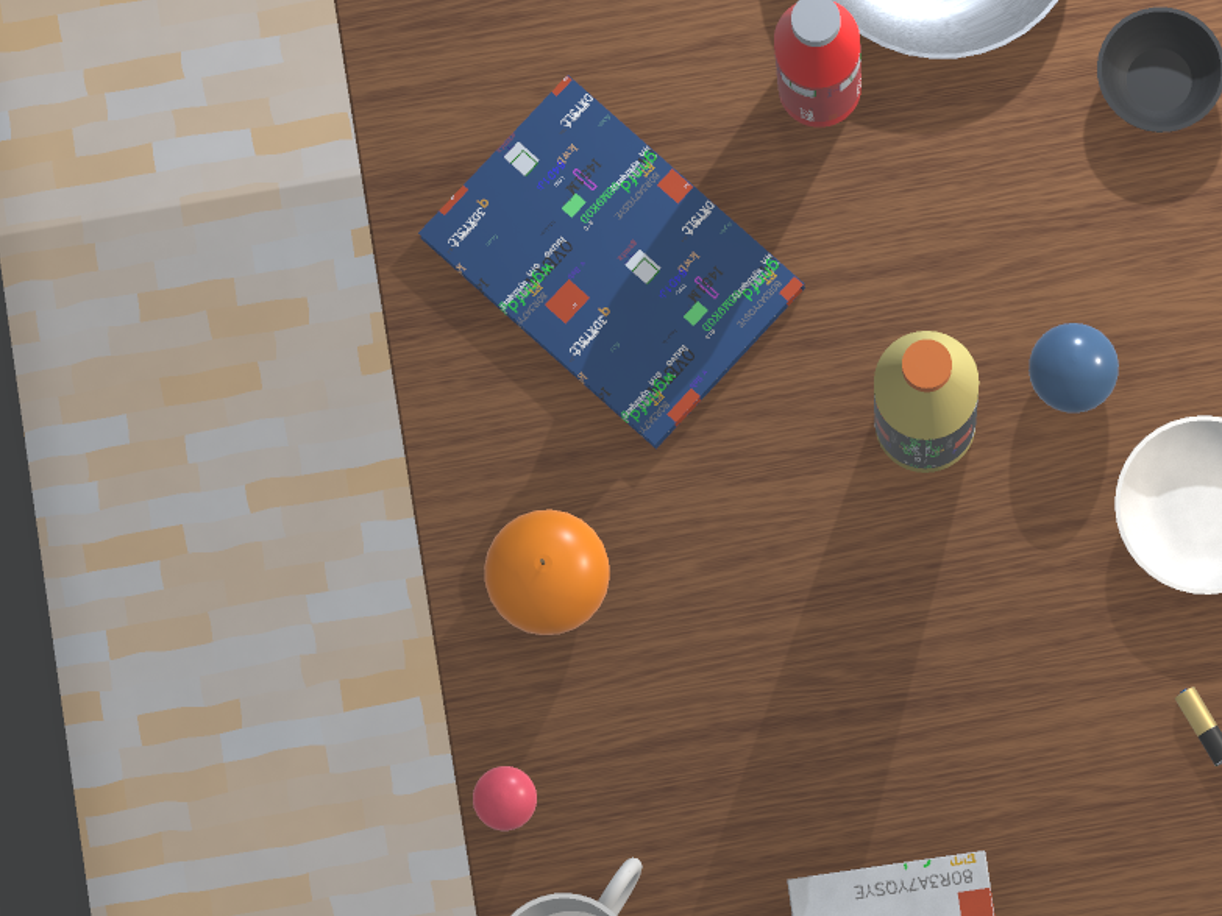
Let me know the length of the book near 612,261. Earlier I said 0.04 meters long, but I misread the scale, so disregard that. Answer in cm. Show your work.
Distance ≈ 335.1 cm
Edge pixels: (494, 155), (731, 367)
Apparent size = √((731 - 494)² + (367 - 155)²) = 318 px
Focal length ≈ 5260 px
Physical size = distance · apparent size / focal length = 335.1 · 318 / 5260 = 20.3 cm
